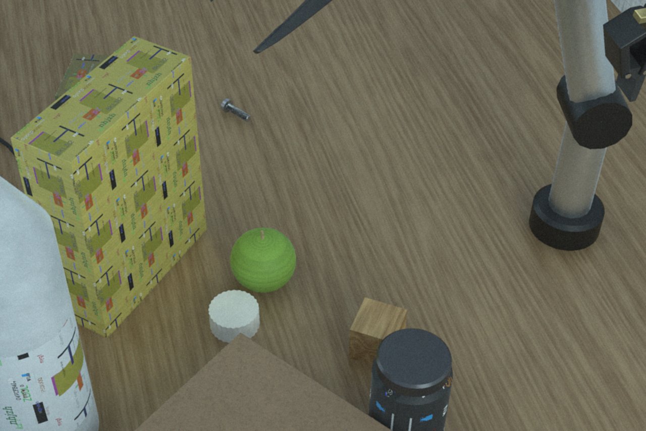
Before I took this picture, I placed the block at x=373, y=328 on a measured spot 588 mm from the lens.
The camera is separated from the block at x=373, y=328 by 588 mm.
